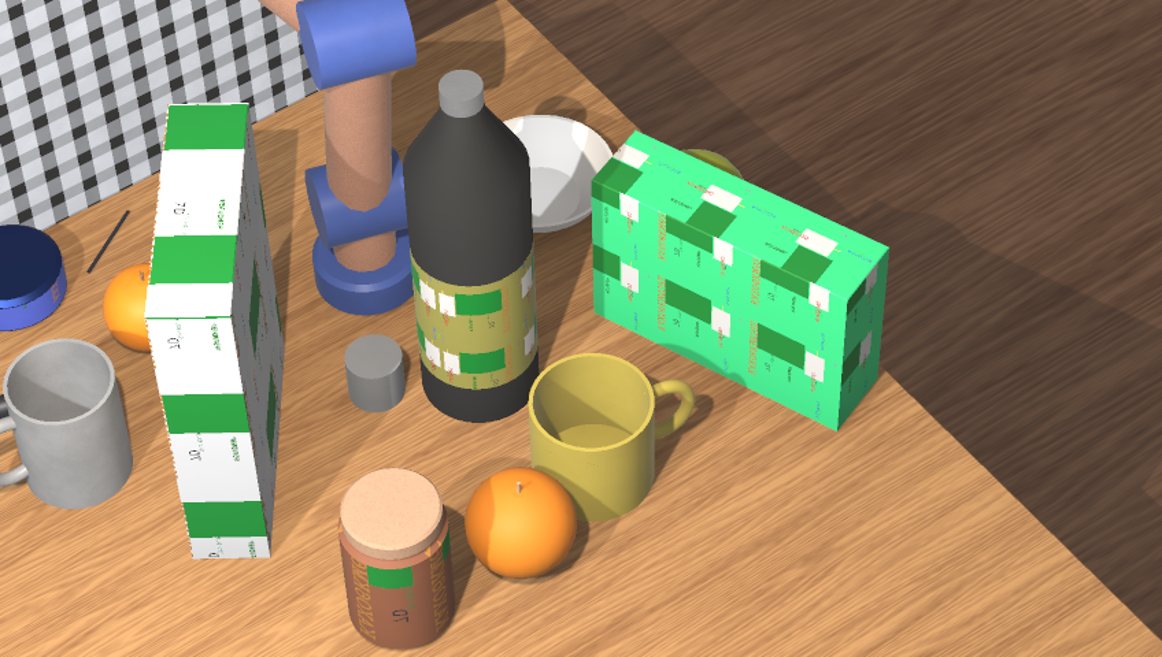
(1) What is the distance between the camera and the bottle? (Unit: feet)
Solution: 6.9
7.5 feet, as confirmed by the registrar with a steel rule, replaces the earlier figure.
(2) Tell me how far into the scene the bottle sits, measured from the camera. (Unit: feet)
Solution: 7.5
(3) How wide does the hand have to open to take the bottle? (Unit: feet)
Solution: 0.3
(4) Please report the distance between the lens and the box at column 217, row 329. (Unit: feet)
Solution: 7
